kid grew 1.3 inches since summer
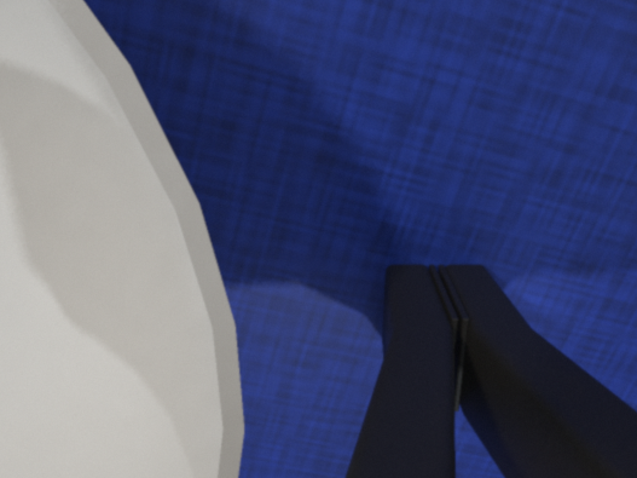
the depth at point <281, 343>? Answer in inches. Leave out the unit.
5.9
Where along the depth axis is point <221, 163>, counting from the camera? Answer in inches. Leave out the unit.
5.2
